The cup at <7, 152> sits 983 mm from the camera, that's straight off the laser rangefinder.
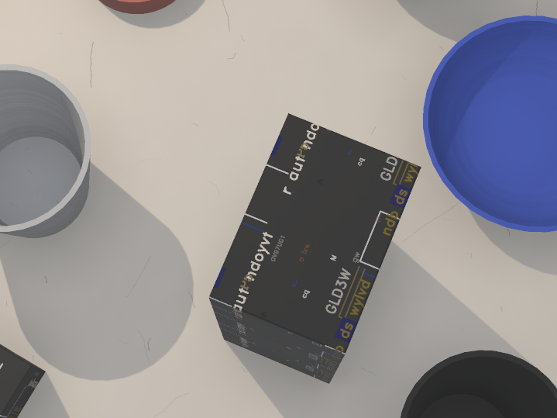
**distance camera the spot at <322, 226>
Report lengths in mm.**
about 748 millimetres

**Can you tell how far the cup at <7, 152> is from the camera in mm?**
983 millimetres

